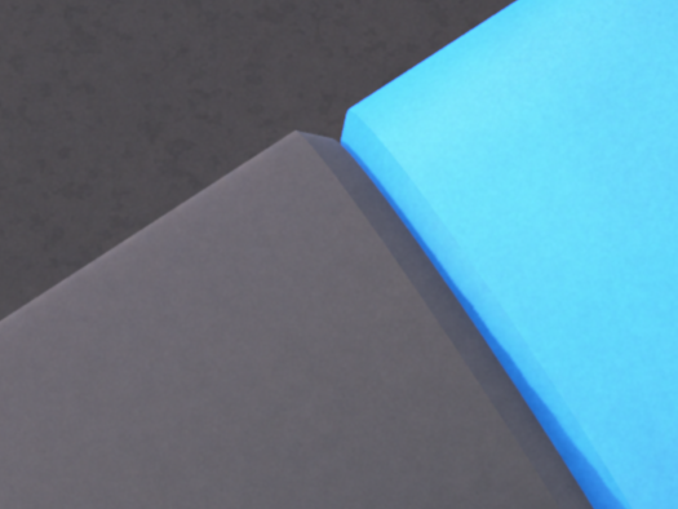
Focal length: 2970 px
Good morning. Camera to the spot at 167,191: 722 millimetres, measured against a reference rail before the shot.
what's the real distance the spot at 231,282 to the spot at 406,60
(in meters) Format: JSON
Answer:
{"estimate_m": 0.459}
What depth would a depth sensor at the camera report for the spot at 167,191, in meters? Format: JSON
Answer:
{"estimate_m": 0.722}
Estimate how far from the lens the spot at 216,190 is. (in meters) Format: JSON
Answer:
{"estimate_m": 0.309}
